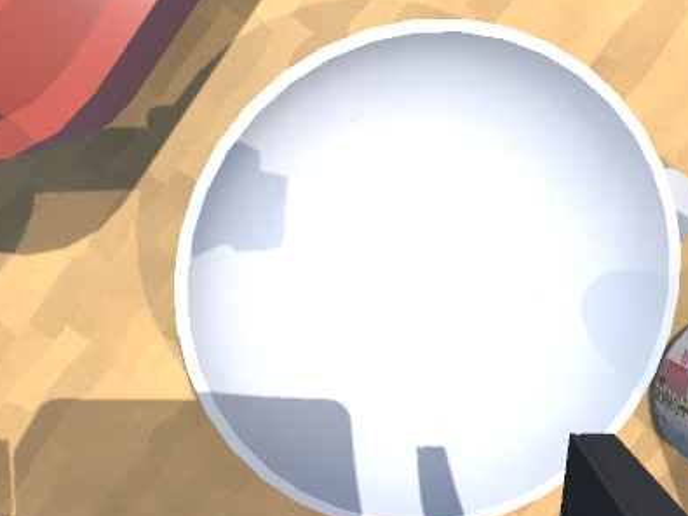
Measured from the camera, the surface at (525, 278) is 0.218 m away.
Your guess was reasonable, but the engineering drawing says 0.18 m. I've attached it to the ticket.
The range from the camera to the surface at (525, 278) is 0.18 m.
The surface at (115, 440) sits 0.172 m from the camera.
